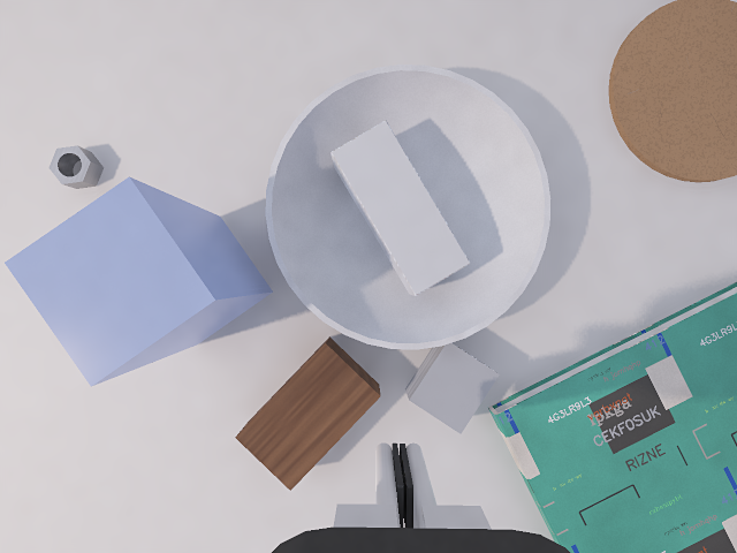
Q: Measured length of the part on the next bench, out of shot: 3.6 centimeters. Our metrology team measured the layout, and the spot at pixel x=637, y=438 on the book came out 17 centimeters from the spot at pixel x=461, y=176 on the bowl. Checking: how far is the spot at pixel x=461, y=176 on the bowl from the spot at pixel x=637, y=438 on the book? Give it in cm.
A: 17 centimeters
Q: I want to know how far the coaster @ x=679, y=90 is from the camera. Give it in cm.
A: 20.4 centimeters
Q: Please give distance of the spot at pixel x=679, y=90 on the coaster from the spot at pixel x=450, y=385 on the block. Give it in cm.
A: 21 centimeters
